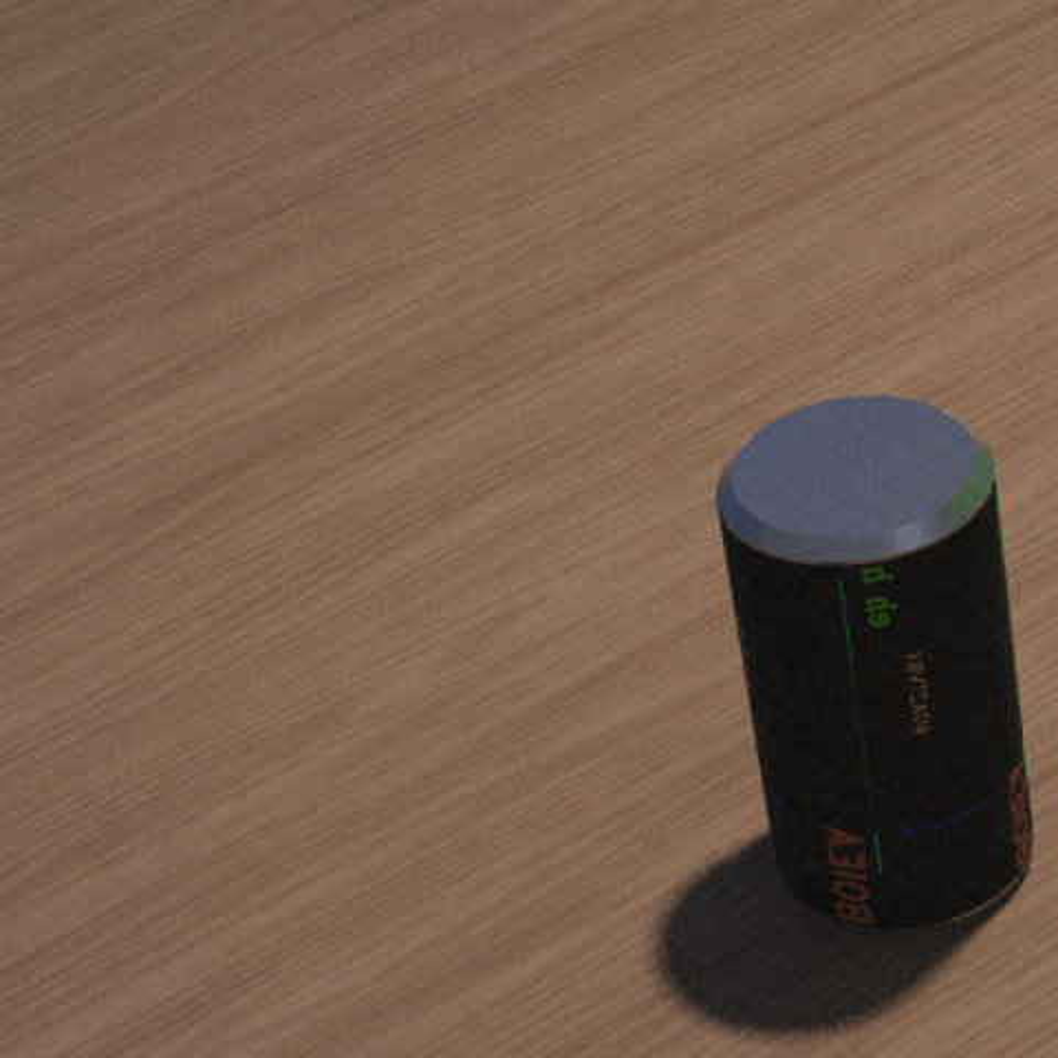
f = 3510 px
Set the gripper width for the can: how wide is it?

6 cm.

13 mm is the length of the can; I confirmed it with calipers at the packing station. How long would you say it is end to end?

It looks closer to 13 cm, so I'd double-check that 13 mm.

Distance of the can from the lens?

82 cm.

